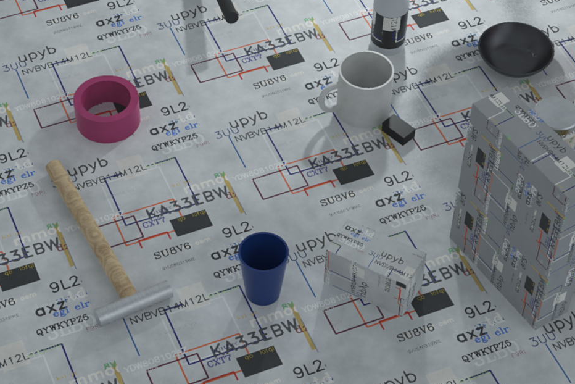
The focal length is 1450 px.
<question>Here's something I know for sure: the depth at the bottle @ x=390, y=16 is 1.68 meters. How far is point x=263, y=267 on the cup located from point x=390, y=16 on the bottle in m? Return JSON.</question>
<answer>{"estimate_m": 0.37}</answer>
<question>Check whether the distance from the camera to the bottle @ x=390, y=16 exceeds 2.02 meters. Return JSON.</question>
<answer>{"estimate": false}</answer>
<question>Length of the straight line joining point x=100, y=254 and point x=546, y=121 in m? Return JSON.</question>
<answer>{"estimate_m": 0.49}</answer>
